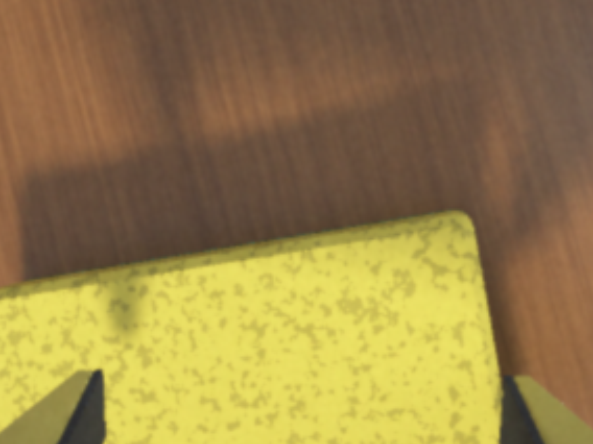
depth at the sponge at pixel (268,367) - 18.1cm
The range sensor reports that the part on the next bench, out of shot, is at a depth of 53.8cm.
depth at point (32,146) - 21.6cm
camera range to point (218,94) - 20.8cm
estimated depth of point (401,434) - 17.7cm
